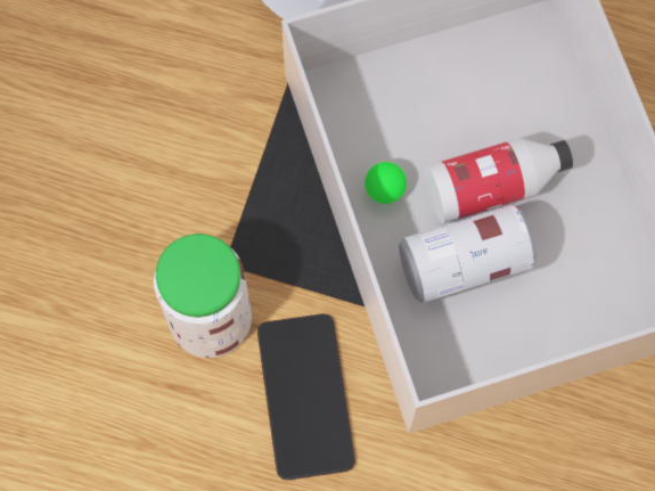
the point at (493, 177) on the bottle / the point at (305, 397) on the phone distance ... 28 centimetres.
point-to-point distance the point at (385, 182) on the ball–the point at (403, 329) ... 15 centimetres.
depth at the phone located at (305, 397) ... 141 centimetres.
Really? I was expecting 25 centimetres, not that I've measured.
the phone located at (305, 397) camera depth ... 141 centimetres.
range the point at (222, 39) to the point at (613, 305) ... 49 centimetres.
